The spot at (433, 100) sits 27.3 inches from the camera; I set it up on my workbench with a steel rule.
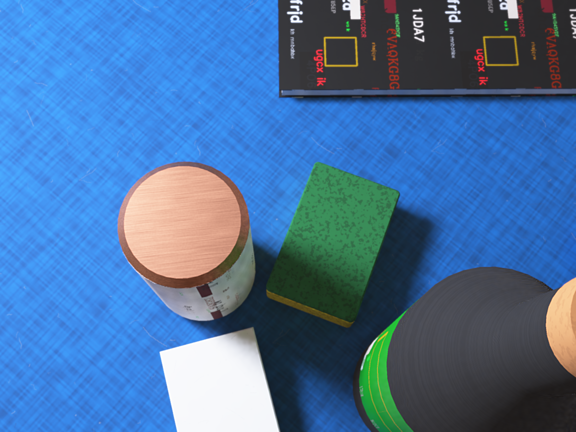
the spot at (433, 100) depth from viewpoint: 27.3 inches
